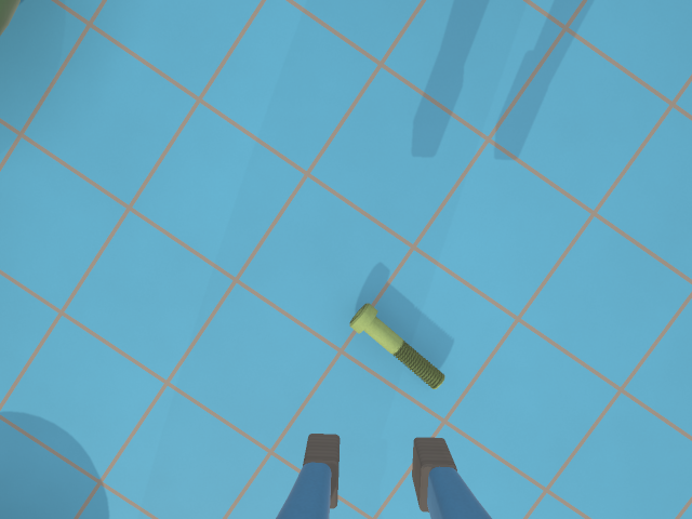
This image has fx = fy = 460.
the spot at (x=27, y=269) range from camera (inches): 8
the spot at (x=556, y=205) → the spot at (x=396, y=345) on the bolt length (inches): 3
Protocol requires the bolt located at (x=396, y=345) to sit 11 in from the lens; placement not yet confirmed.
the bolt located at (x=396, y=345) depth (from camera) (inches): 7
